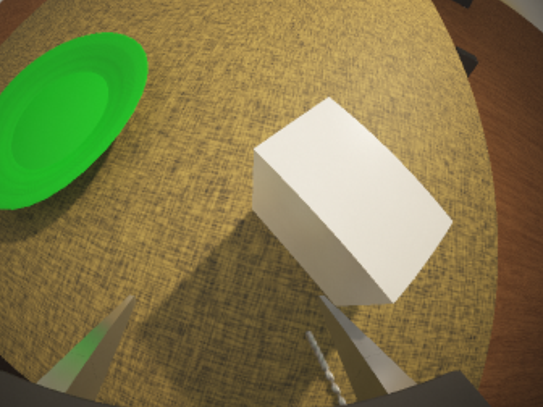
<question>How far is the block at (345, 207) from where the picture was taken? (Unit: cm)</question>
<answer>approx. 10.5 cm</answer>
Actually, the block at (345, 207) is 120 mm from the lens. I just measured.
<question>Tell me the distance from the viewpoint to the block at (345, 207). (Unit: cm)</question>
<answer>12 cm</answer>
